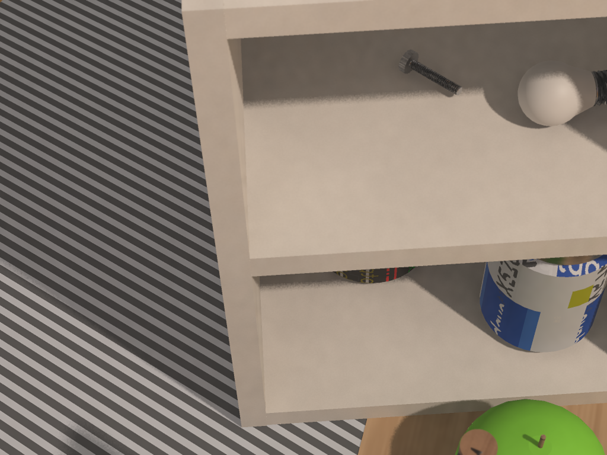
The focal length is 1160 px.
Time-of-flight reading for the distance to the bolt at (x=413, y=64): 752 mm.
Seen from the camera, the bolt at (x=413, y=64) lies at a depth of 752 mm.
